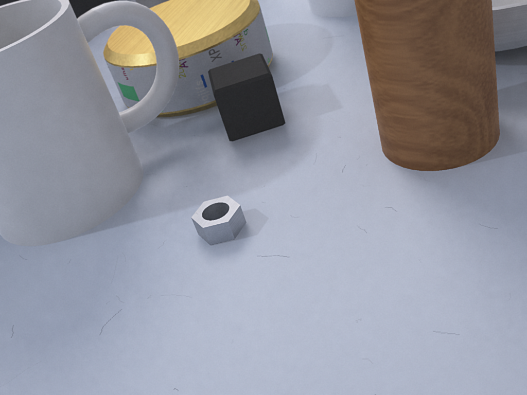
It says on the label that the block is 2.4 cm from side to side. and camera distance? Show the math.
Physical size ≈ 2.4 cm, as given
Edge pixels: (217, 106), (275, 87)
Size in pixels = √((275 - 217)² + (106 - 87)²) = 61 px
Focal length ≈ 640 px
Depth = focal length · physical size / size in pixels = 640 · 2.4 / 61 = 25.2 cm
